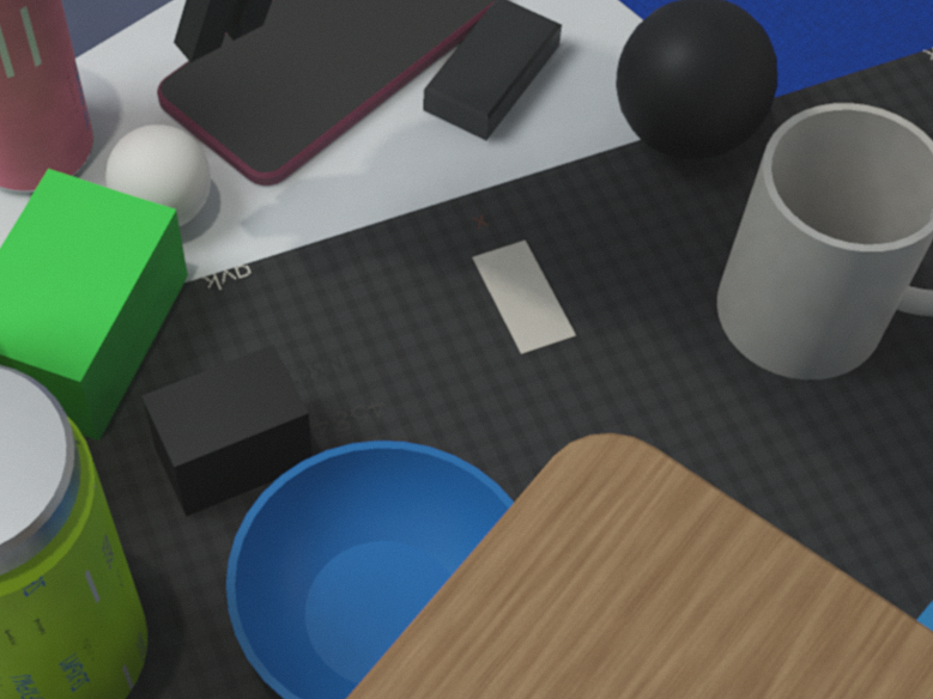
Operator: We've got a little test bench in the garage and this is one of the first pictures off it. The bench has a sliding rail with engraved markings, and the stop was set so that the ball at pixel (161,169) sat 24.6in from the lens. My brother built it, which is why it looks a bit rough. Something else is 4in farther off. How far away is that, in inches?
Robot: 28.6
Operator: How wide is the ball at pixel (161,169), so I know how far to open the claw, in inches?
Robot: 1.6
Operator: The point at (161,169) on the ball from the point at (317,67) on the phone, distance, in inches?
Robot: 4.2
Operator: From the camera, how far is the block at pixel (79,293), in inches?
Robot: 23.2
